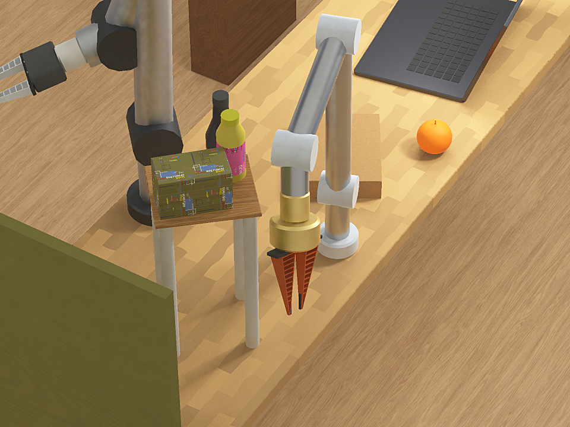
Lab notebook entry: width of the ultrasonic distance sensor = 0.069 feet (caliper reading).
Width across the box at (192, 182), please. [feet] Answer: Looks like 0.4 feet.
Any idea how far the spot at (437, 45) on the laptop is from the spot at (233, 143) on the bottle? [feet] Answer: Just about 3.1 feet.
